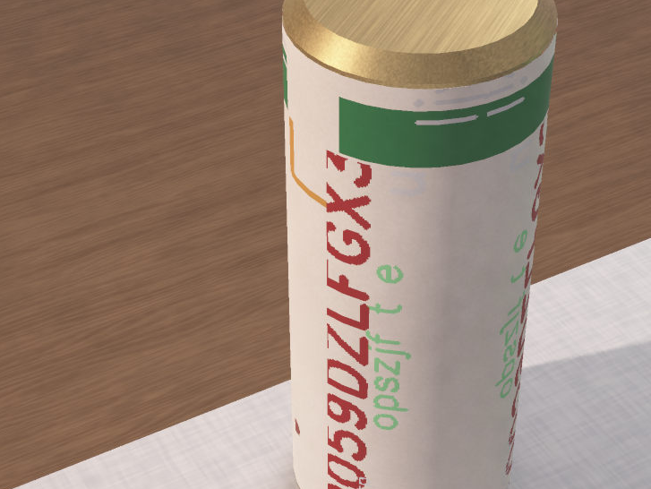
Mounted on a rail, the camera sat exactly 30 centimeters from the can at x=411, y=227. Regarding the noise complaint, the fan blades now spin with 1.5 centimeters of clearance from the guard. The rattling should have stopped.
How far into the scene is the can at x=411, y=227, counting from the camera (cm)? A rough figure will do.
30 centimeters
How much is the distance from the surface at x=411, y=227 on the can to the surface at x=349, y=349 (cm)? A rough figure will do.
4 centimeters
